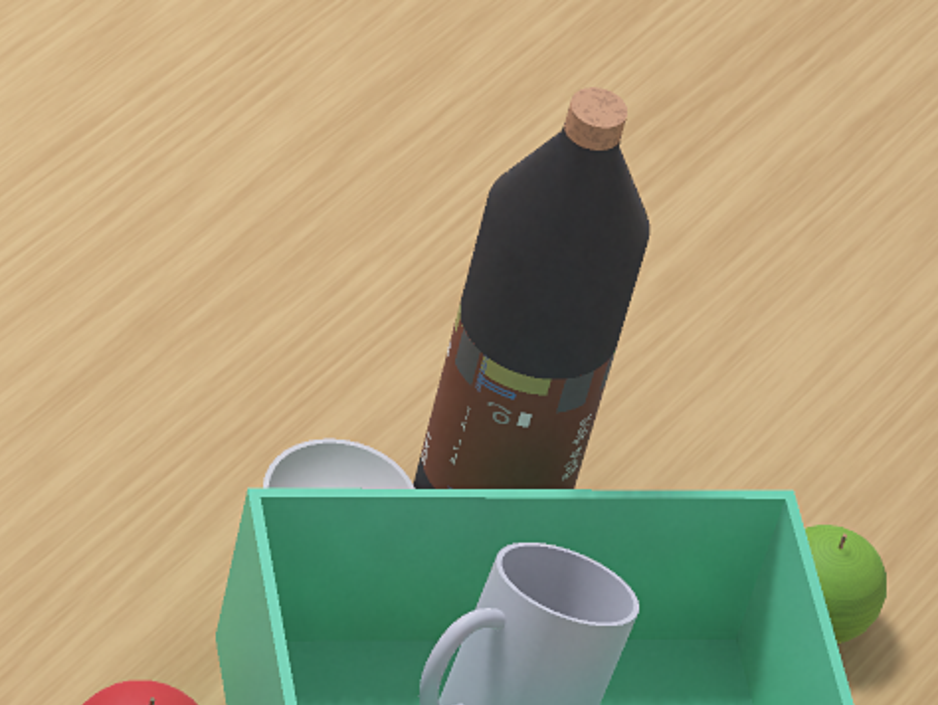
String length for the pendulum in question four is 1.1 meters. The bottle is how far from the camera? 2.28 meters
